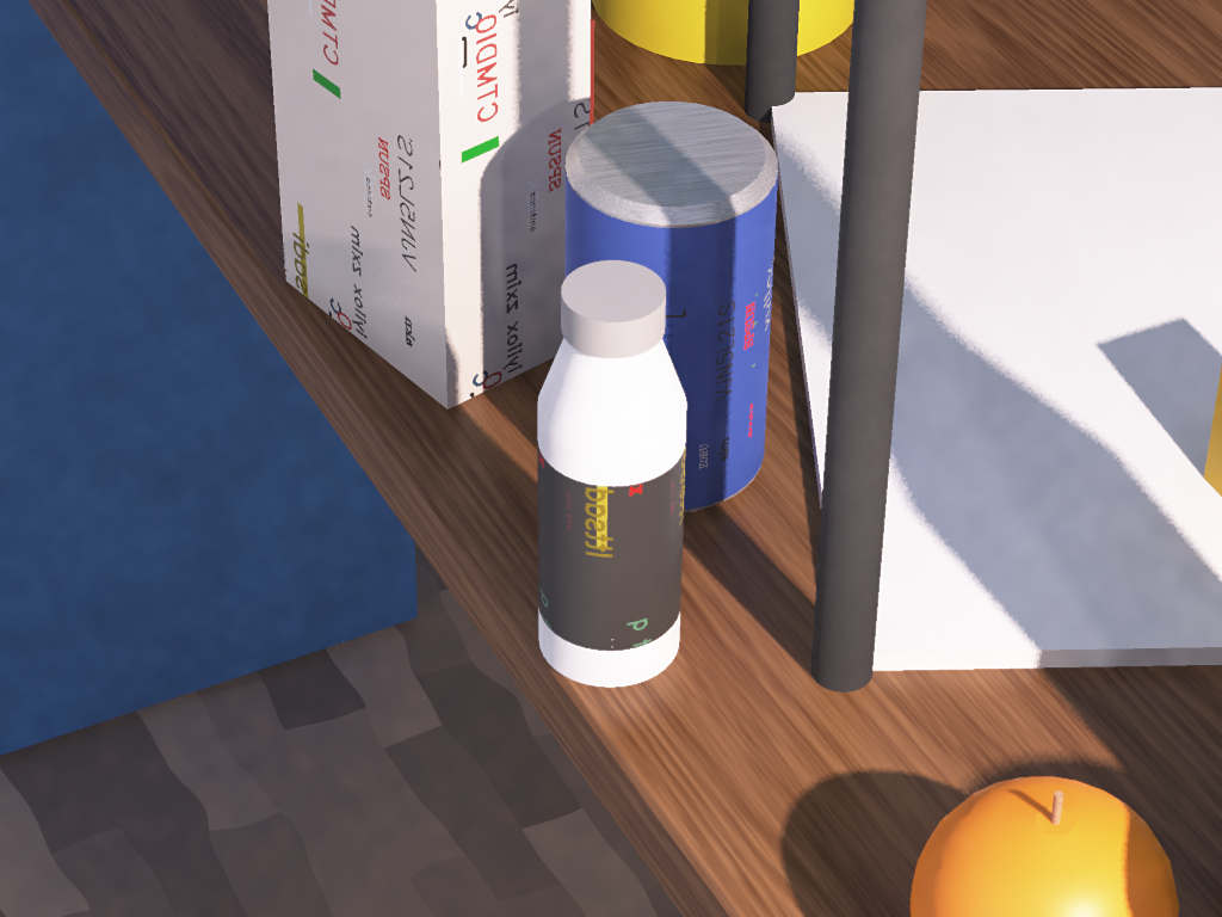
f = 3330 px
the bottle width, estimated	1.7 inches
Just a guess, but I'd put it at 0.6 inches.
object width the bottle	1.7 inches
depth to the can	40 inches
